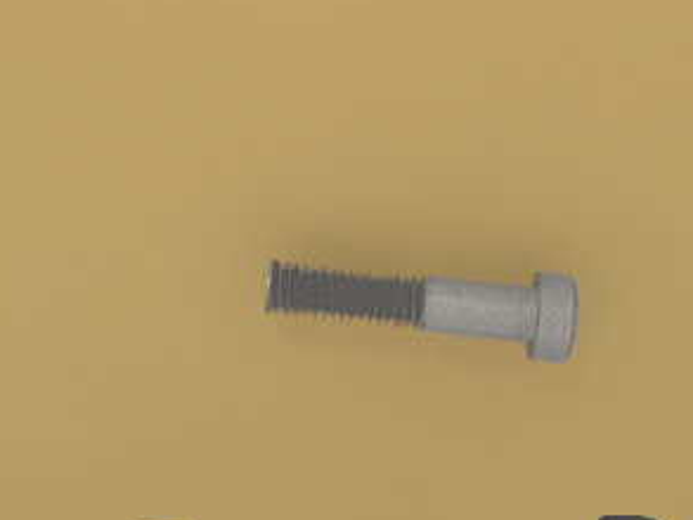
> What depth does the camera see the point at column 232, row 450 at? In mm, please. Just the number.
198
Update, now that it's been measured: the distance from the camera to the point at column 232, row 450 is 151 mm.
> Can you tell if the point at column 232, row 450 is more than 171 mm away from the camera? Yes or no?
no
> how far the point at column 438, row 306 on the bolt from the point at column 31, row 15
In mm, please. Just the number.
53
